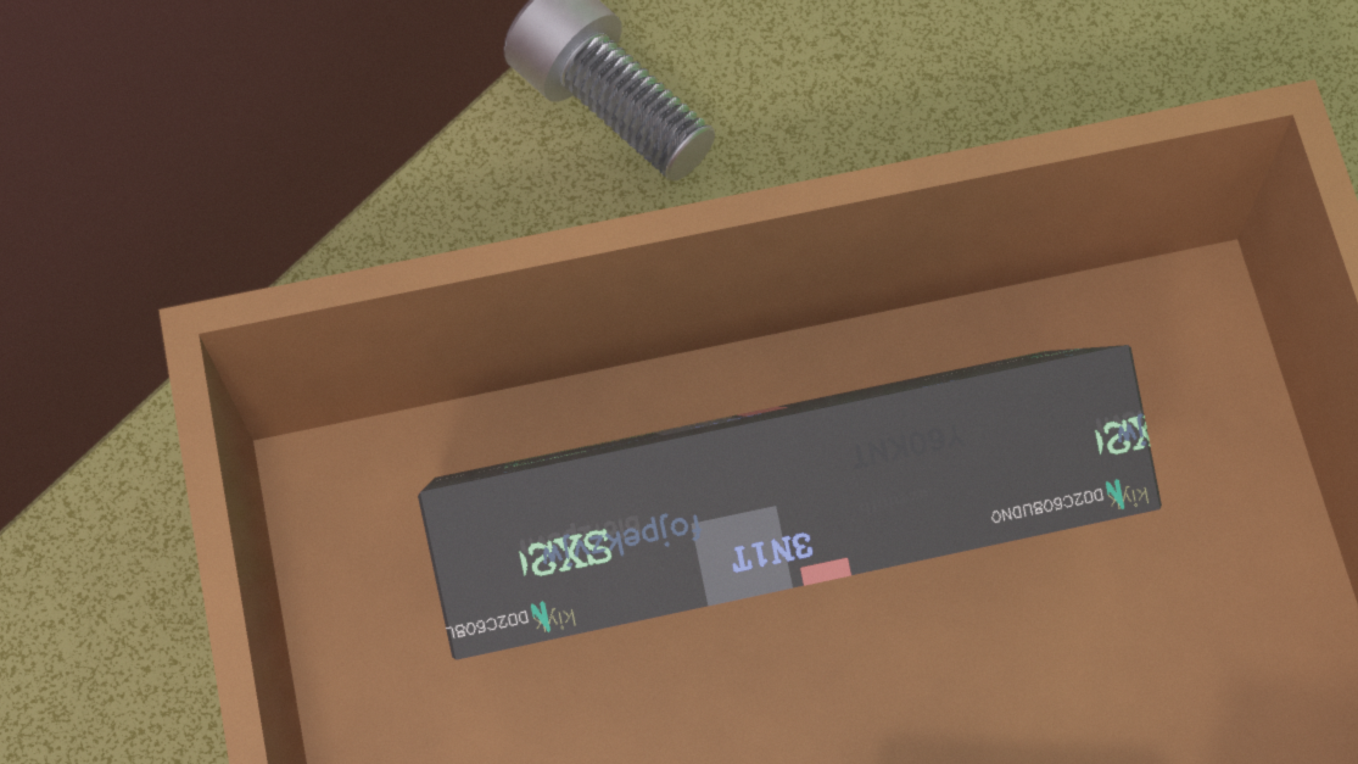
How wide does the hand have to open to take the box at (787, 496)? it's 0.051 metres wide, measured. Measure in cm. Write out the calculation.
Actual size = 5.1 cm (from the question)
There's nothing to calculate: the width is 5.1 cm.
